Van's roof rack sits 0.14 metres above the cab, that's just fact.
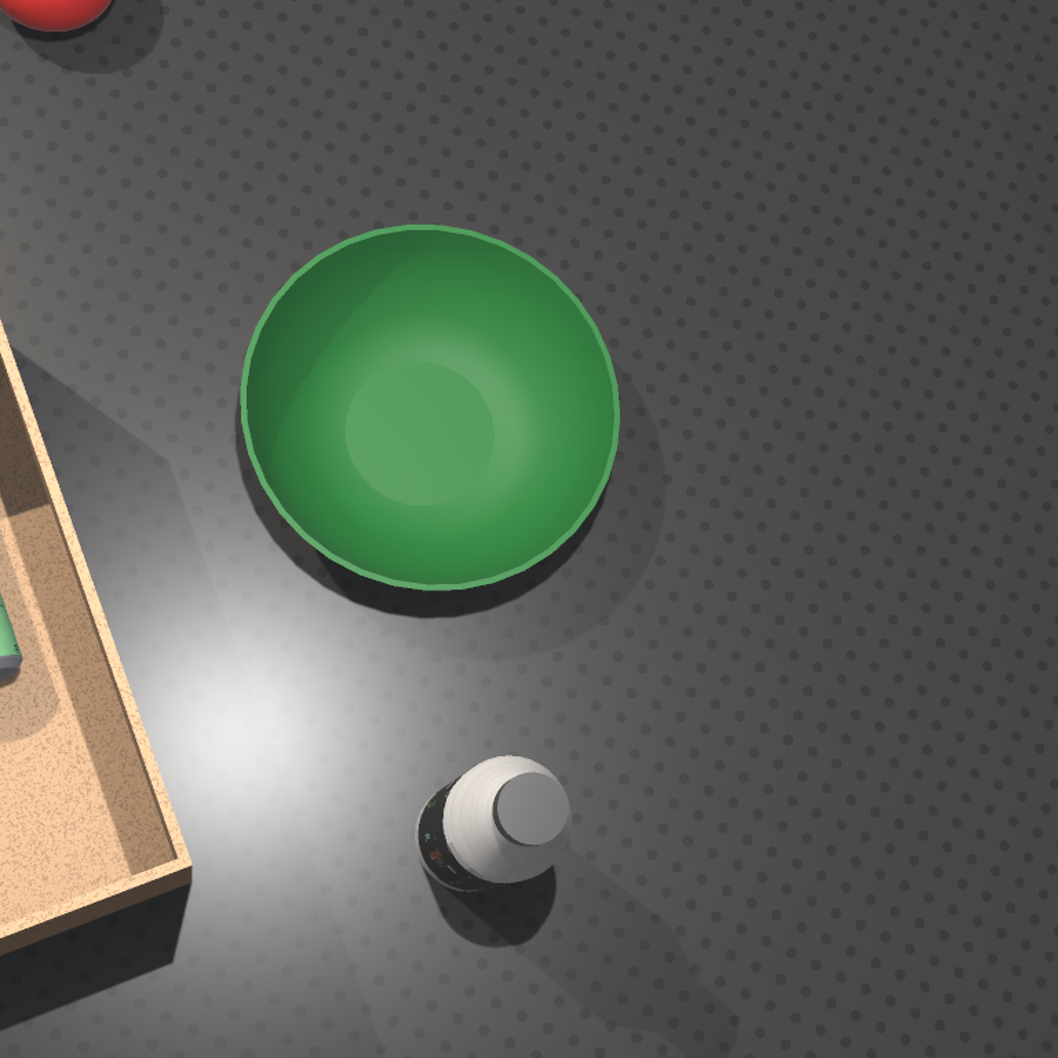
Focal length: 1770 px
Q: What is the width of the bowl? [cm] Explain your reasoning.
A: Depth ≈ 90.1 cm
Opposite edges: (295, 273), (564, 541)
Span in pixels = √((564 − 295)² + (541 − 273)²) = 380 px
Physical span = depth × span in pixels / focal length = 90.1 × 380 / 1770 = 19.3 cm
